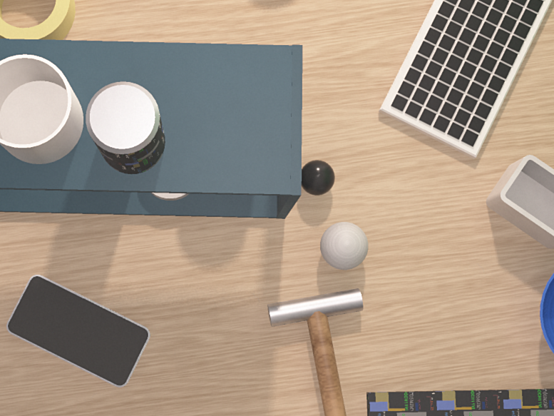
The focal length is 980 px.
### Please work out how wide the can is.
6.3 cm

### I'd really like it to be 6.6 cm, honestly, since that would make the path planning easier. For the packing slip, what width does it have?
6.3 cm

